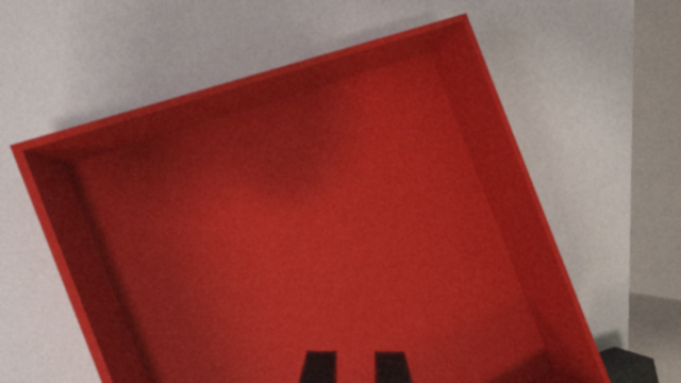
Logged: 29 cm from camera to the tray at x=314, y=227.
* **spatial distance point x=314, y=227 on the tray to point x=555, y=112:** 23.8 cm
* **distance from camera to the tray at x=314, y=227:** 29 cm
